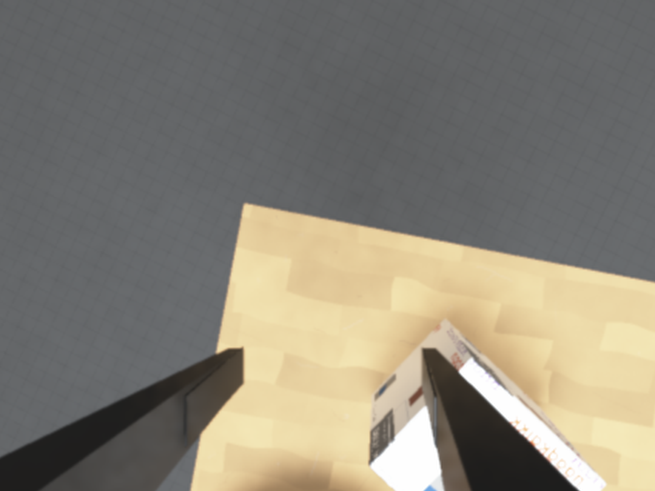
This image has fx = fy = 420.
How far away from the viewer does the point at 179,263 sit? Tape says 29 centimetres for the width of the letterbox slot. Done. approx. 27.4 centimetres
